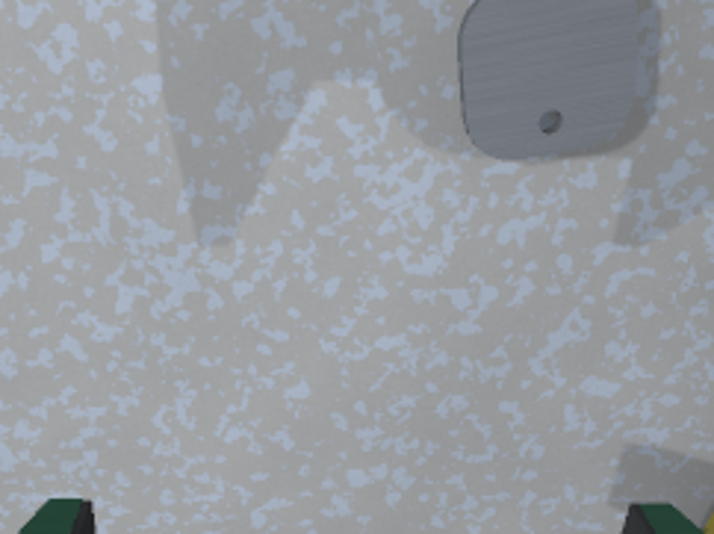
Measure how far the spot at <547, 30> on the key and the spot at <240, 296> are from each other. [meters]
approx 0.069 m
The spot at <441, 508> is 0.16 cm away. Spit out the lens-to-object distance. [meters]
That 0.16 cm doesn't fit this picture. I'd estimate 0.164 m.
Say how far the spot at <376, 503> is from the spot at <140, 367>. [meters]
~0.061 m
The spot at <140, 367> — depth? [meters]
0.14 m or so.
